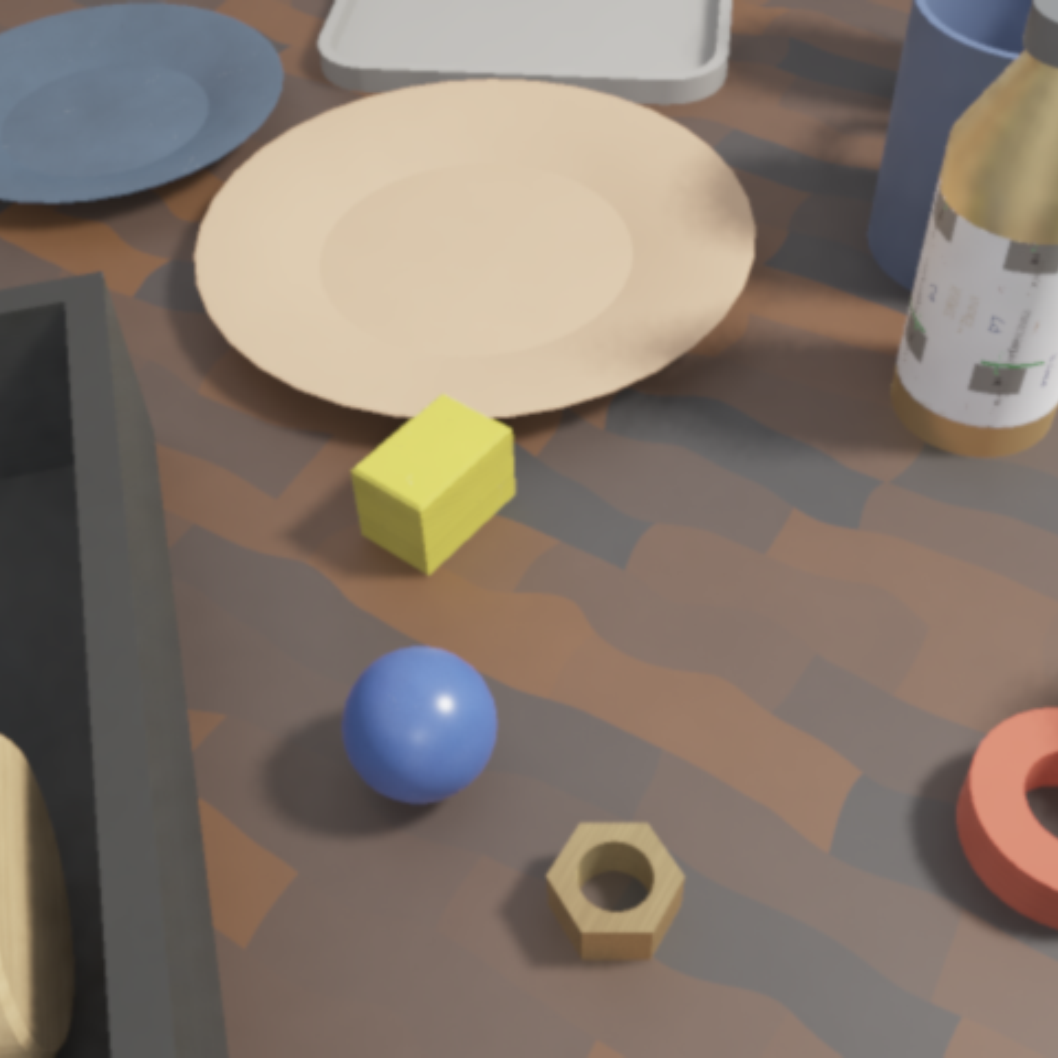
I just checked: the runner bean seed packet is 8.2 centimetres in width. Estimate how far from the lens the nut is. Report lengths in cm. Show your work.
True size ≈ 3.6 cm
Edges: (547, 891), (682, 891)
Size in the image = 682 - 547 = 135 px
Focal length ≈ 1360 px
Distance from the camera = focal length · true size / size in the image = 1360 · 3.6 / 135 = 36.3 cm
